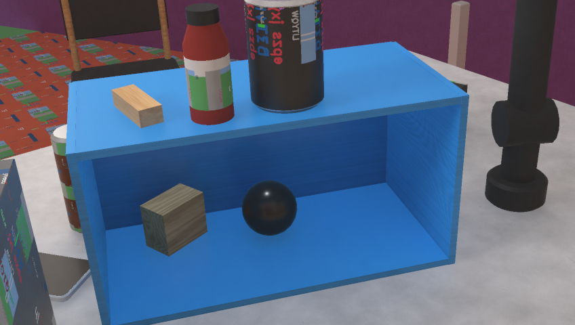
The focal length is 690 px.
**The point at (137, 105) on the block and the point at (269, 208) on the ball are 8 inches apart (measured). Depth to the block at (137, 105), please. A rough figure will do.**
roughly 24 inches

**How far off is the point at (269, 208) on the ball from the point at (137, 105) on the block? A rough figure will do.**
8 inches

